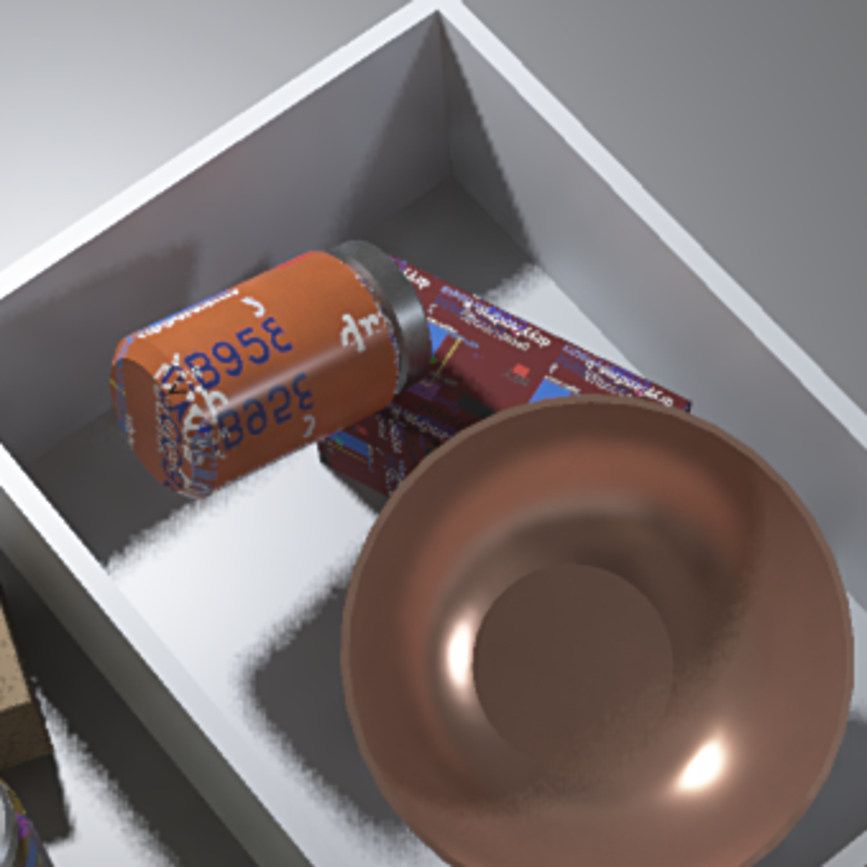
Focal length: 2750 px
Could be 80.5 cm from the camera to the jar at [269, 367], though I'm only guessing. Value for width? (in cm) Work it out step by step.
Depth ≈ 100.0 cm
Opposite edges: (233, 287), (310, 442)
Size in pixels = √((310 - 233)² + (442 - 287)²) = 173 px
True size = depth · size in pixels / focal length = 100.0 · 173 / 2750 = 6.3 cm
